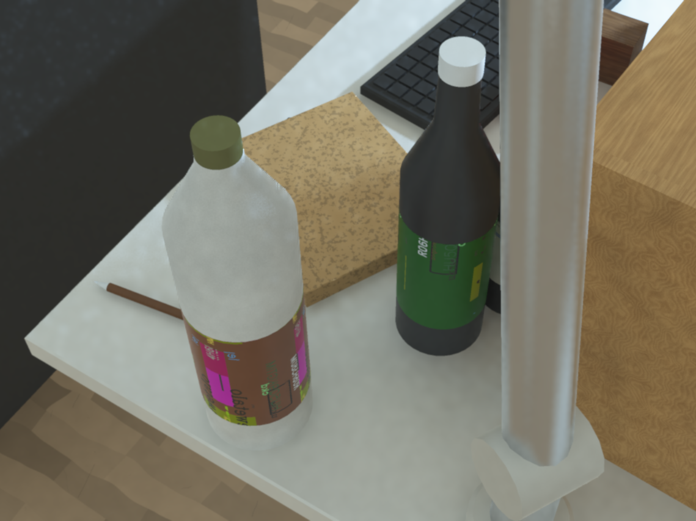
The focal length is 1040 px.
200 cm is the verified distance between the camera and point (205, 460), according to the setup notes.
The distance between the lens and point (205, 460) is 200 cm.
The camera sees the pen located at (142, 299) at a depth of 119.7 cm.
